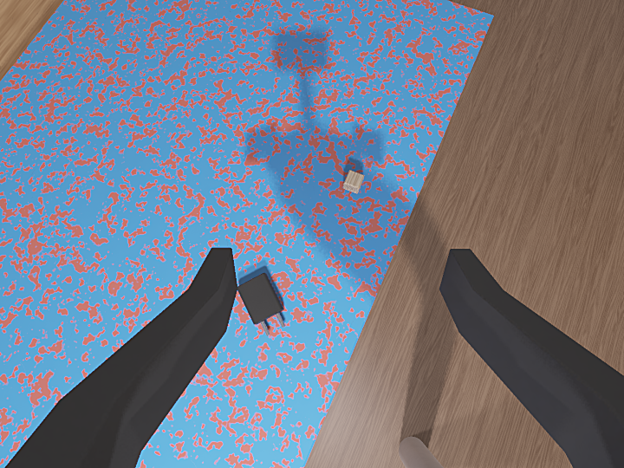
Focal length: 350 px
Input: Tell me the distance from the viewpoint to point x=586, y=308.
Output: Approximately 1231 millimetres.
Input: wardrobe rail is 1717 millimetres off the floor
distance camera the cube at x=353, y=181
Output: About 413 millimetres from the camera.
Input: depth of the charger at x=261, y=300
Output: It's roughly 384 millimetres from the lens.
